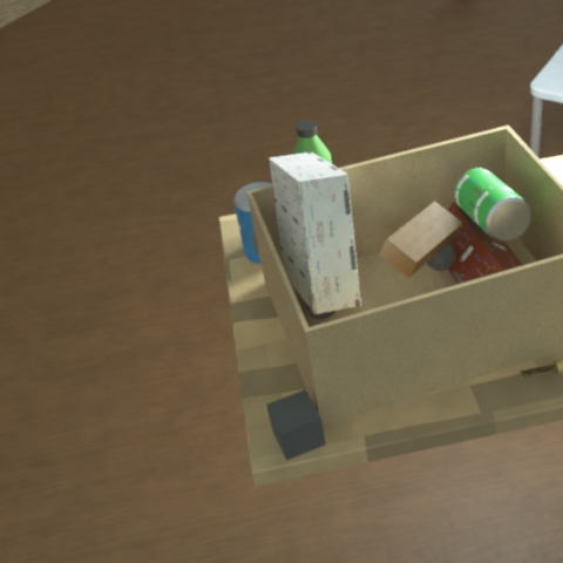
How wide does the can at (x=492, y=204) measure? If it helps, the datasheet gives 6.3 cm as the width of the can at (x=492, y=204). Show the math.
Actual size ≈ 6.3 cm (as stated)
So the width is 6.3 cm.
